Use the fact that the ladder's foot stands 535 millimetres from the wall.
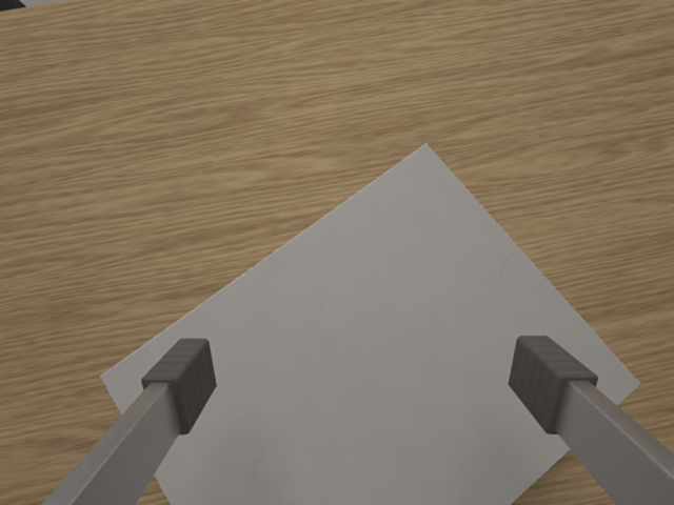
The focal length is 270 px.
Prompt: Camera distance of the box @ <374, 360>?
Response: I'd estimate 120 millimetres.

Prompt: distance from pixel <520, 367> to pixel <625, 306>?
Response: Close to 191 millimetres.

